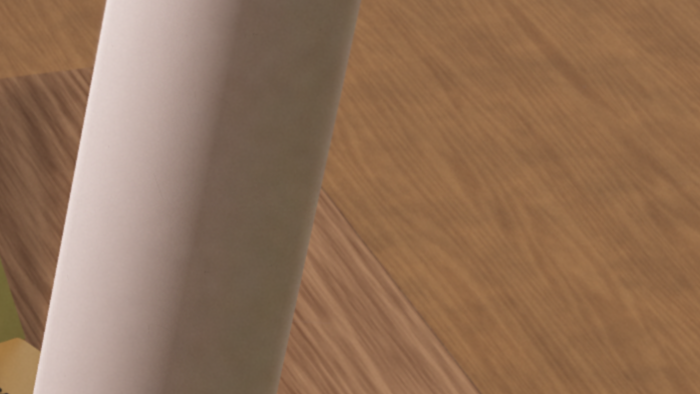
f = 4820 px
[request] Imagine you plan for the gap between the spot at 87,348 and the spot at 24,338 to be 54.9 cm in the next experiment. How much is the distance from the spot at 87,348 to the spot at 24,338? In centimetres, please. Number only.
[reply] 67
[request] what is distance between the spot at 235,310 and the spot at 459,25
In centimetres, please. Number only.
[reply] 265.4
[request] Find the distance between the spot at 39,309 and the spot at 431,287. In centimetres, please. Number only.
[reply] 156.2
